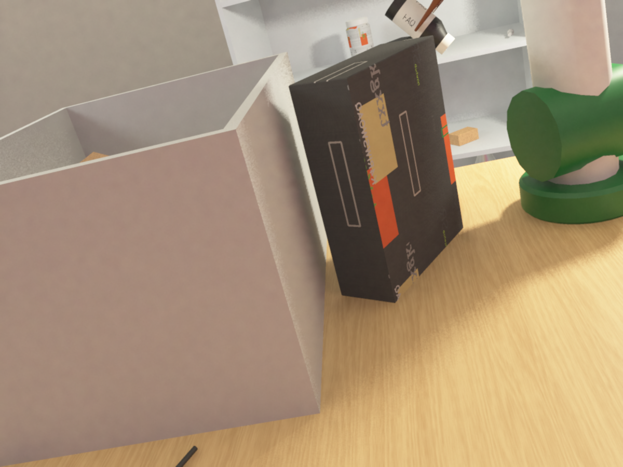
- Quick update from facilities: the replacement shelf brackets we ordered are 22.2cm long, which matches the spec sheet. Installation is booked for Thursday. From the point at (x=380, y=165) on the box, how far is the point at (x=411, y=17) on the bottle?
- approximately 46.1cm
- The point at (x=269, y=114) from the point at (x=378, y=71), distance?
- approximately 10.3cm
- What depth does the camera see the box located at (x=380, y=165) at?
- approximately 52.4cm
